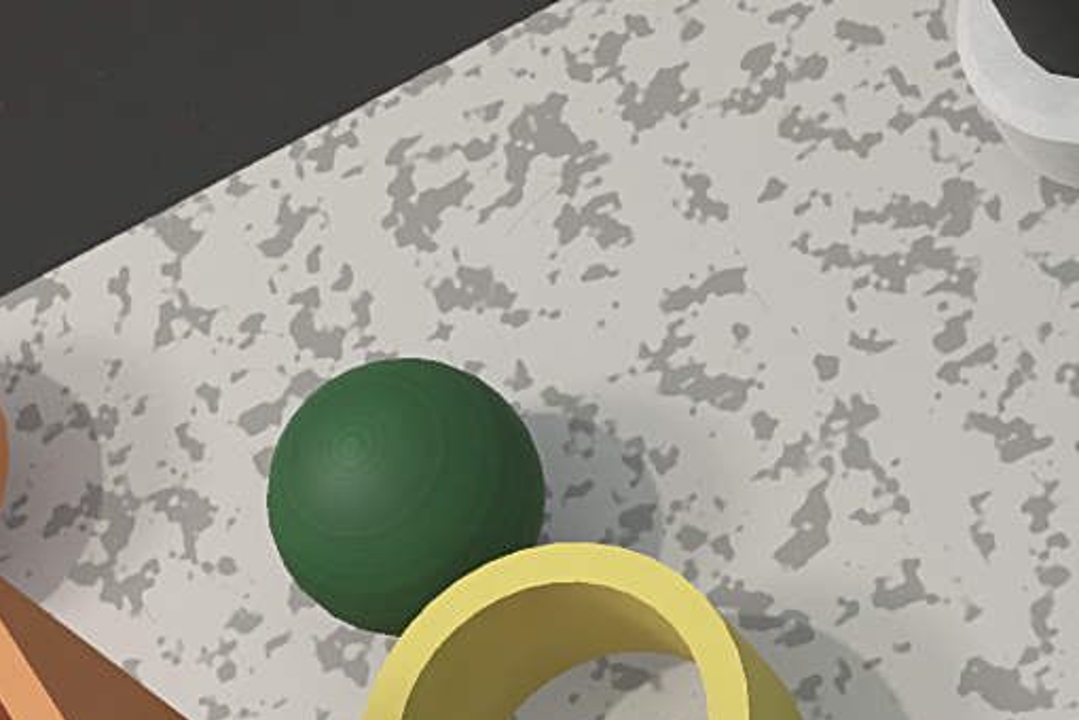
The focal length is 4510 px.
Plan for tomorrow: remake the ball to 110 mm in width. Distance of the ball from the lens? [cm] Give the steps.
Real size ≈ 6.5 cm
Endpoints: (284, 562), (513, 409)
Size in pixels = √((513 − 284)² + (562 − 409)²) = 275 px
Depth = focal length × real size / size in pixels = 4510 × 6.5 / 275 = 106.6 cm
